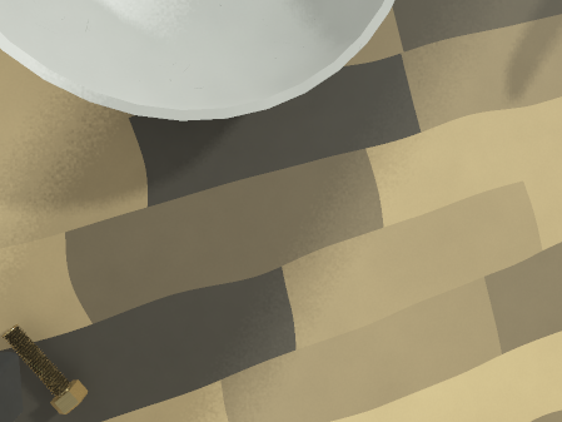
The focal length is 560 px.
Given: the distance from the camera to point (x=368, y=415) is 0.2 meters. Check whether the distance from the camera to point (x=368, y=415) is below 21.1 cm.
Yes
